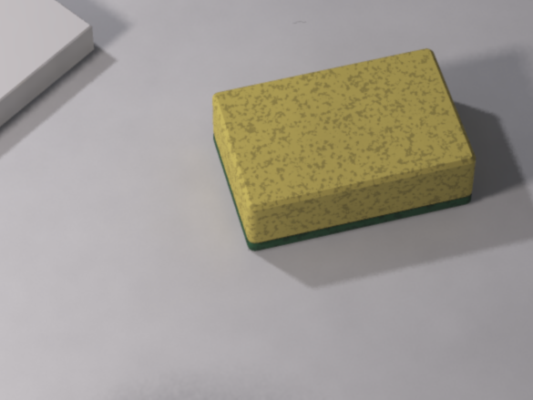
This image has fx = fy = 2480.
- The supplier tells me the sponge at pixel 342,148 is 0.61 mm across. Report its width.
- About 80 mm, going by the photo. Is 0.61 mm a typo?
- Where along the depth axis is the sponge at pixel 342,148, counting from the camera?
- Approximately 1198 mm.
